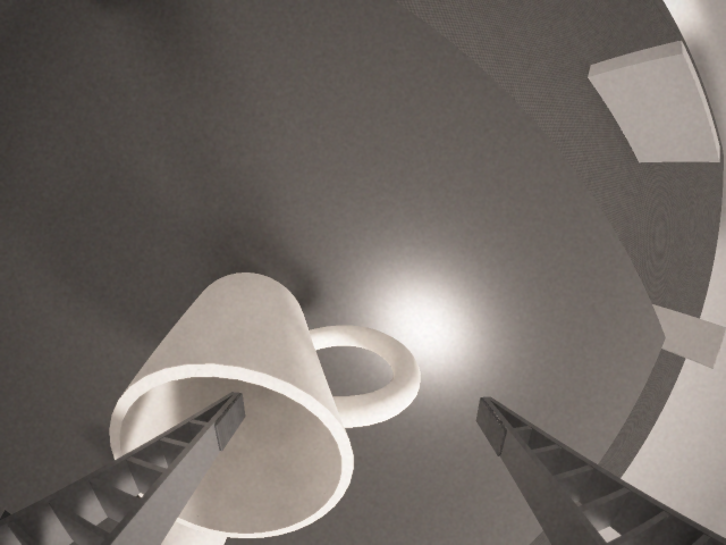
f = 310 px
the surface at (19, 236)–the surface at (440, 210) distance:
27 centimetres
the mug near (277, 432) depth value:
11.7 centimetres
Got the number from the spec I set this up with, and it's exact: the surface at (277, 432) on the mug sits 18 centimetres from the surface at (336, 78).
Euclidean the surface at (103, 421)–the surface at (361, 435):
18.3 centimetres
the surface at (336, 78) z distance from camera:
15 centimetres
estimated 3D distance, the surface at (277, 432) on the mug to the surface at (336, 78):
18 centimetres
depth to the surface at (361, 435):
19.5 centimetres
